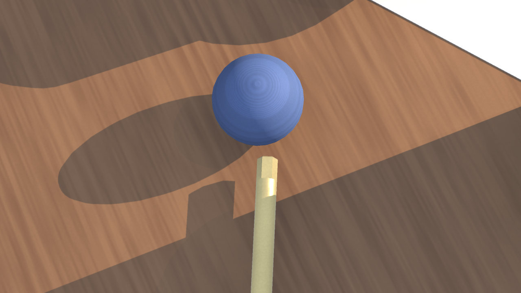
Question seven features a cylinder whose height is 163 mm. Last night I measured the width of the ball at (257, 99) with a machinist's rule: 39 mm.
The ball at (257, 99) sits 415 mm from the camera.
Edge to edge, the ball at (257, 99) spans 39 mm.
